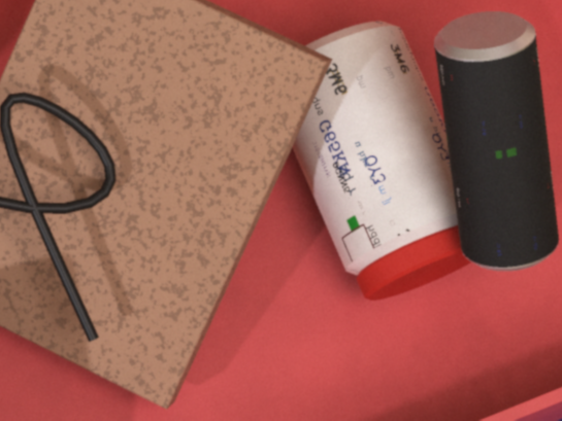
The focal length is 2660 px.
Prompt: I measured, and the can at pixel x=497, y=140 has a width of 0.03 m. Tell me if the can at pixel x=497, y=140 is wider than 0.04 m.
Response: No.

